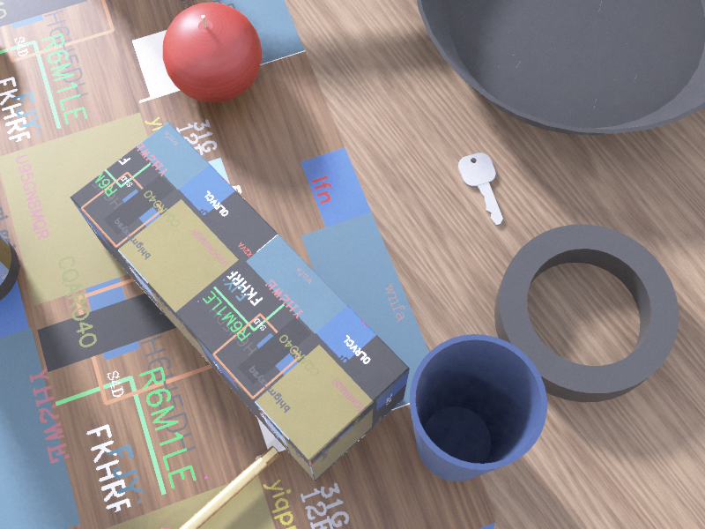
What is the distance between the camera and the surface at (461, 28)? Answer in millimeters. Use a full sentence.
The range from the camera to the surface at (461, 28) is 662 millimeters.
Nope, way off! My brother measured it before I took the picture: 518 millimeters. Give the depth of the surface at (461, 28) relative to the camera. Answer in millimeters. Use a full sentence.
The surface at (461, 28) has a depth from the camera of 518 millimeters.
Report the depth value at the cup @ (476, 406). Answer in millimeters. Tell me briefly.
The scene depth at the cup @ (476, 406) is 431 millimeters.
